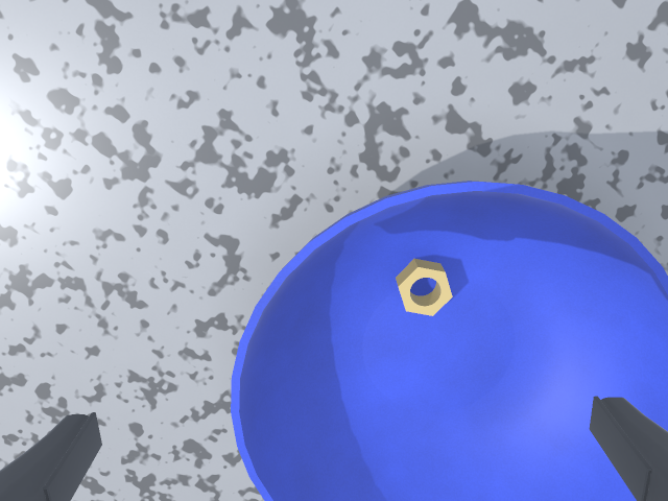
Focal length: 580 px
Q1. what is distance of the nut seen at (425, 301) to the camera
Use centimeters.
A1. I'd estimate 23.7 cm.

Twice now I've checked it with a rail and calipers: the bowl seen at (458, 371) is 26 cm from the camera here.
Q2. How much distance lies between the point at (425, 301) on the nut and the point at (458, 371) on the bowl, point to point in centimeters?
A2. I get 4.2 cm.

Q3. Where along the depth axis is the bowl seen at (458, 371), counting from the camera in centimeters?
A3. The answer is 26 cm.

